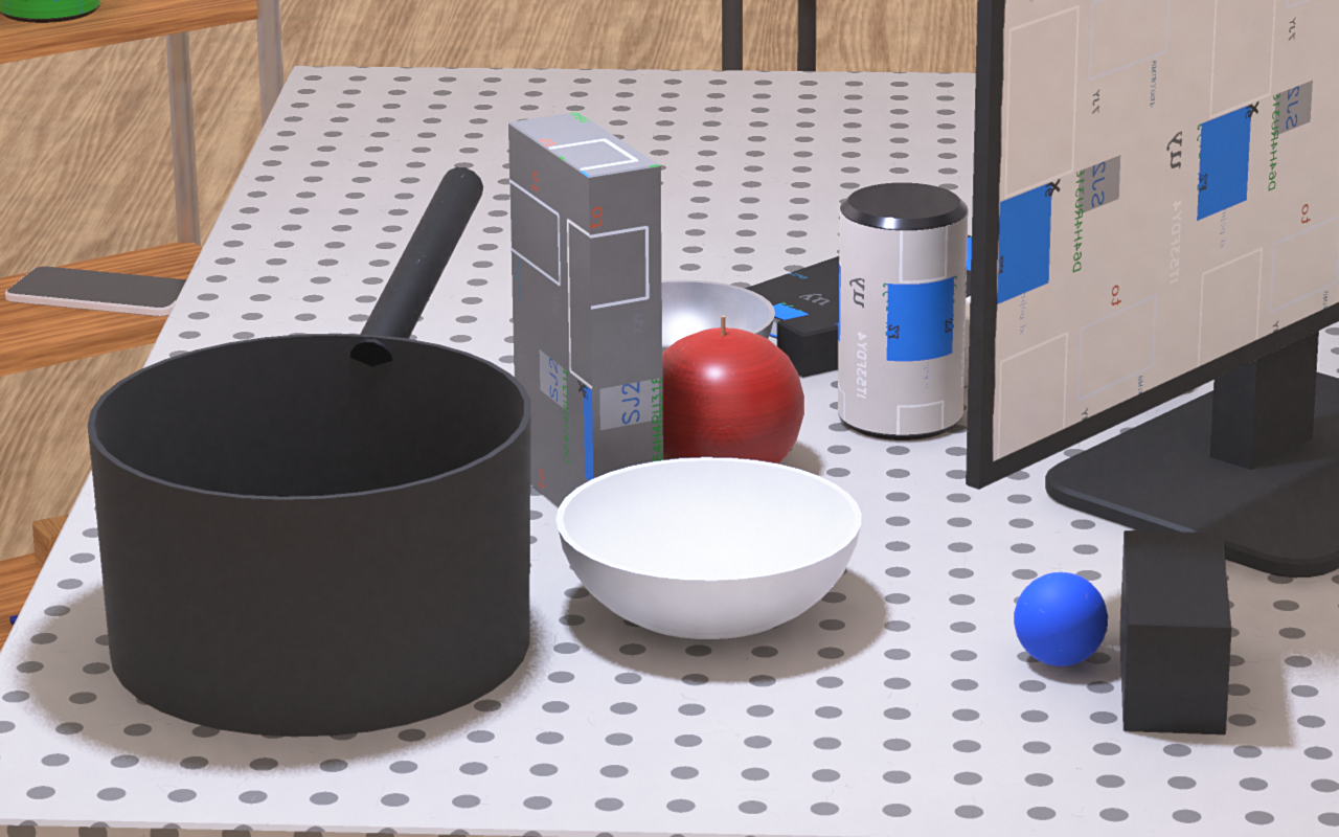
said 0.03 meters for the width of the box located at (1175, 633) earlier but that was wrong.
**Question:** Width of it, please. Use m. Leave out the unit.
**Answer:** 0.05

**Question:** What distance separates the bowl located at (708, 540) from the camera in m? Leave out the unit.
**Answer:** 1.86

